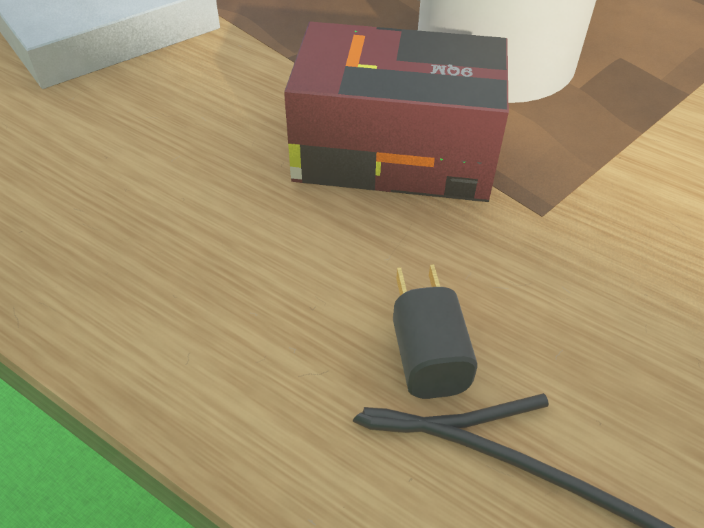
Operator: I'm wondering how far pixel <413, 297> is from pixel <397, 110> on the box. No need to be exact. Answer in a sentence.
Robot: It's about 8 centimeters.
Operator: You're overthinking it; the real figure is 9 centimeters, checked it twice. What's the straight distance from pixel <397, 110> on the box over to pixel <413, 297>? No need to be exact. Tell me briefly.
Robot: According to the information above, 9 centimeters.
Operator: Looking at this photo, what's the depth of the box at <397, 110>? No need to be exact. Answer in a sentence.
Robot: The depth is 30 centimeters.
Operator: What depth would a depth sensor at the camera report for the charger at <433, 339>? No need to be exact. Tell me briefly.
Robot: Depth: 25 centimeters.
